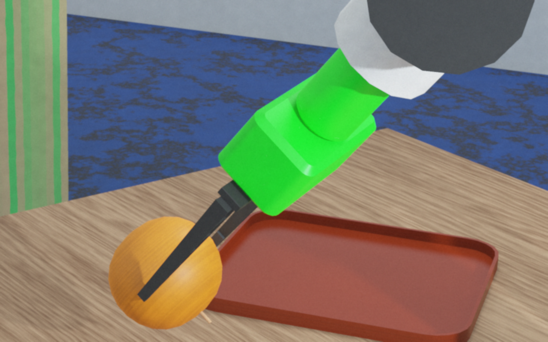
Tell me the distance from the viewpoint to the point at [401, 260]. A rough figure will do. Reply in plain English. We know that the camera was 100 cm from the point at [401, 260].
You said it's 100 cm.
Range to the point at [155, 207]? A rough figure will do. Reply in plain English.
Depth: 108 cm.
